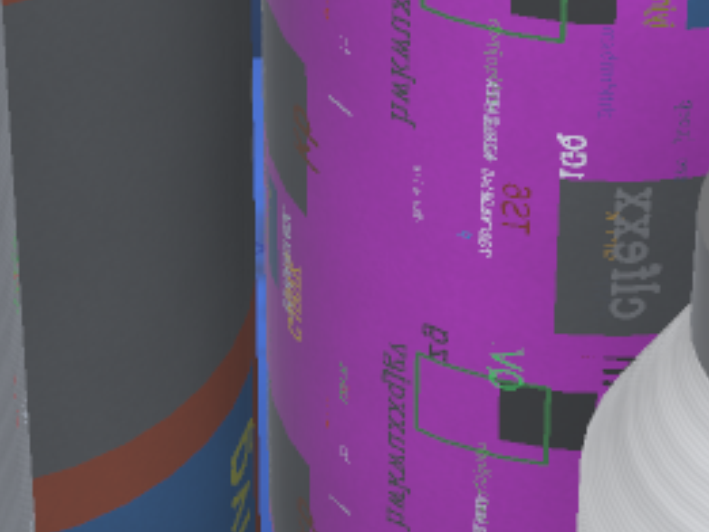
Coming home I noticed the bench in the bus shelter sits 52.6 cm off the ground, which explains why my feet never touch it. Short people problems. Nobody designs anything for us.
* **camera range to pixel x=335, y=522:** 48.1 cm.
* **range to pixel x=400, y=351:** 45.6 cm.
